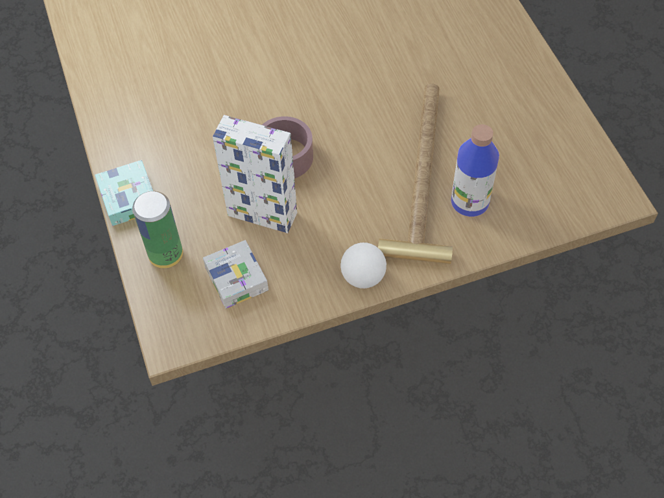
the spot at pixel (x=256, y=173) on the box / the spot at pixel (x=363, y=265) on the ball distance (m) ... 0.2
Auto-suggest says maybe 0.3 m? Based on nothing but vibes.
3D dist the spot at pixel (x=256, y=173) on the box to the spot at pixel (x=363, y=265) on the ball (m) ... 0.2
